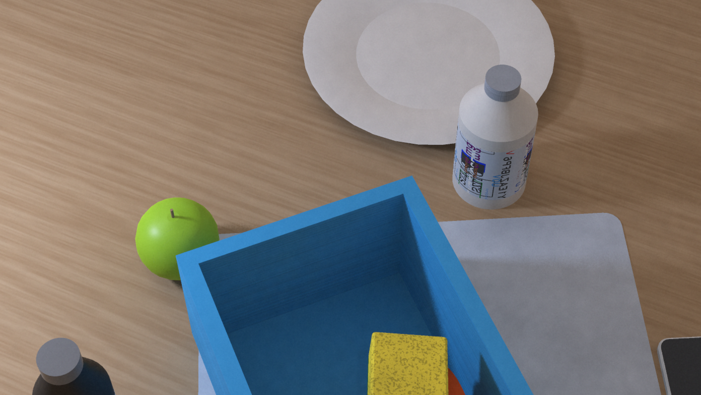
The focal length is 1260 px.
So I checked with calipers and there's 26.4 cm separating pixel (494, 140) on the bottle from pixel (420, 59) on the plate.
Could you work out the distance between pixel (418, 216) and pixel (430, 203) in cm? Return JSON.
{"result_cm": 19.9}
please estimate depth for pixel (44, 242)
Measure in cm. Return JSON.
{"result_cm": 142.4}
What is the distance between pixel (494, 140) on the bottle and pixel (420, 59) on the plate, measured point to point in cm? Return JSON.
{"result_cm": 26.4}
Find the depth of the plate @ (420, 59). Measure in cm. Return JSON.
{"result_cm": 157.8}
